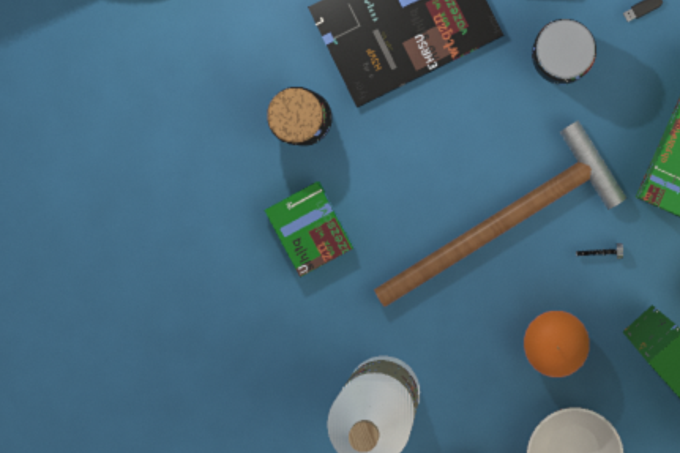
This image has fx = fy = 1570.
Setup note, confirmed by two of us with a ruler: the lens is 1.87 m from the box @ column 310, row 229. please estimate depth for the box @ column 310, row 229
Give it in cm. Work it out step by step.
Depth = 187.0 cm (your figure)
There's nothing to calculate: the depth is 187.0 cm.
